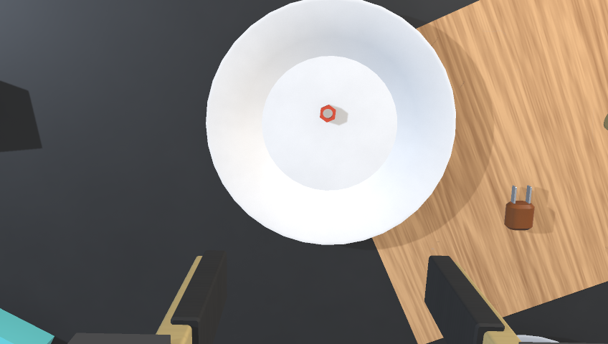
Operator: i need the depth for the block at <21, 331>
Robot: about 442 millimetres
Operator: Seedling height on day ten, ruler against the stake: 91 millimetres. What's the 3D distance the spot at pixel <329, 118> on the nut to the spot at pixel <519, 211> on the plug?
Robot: about 182 millimetres
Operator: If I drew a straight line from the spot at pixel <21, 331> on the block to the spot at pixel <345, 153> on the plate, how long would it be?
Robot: about 365 millimetres
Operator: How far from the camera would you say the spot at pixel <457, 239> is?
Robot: about 410 millimetres
